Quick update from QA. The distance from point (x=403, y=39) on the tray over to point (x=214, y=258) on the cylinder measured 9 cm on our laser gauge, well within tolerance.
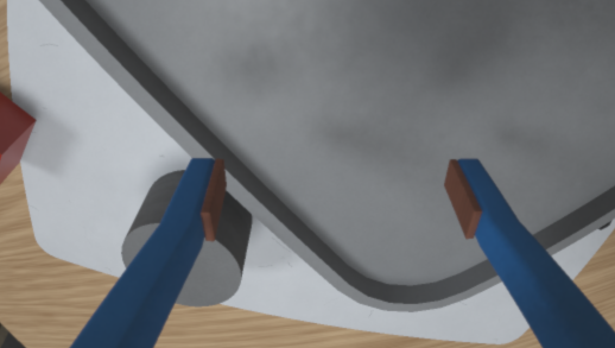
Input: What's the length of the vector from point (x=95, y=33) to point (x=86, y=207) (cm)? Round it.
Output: approx. 8 cm
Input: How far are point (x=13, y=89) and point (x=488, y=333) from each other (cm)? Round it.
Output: approx. 25 cm
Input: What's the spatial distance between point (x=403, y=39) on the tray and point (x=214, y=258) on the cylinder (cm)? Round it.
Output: 9 cm
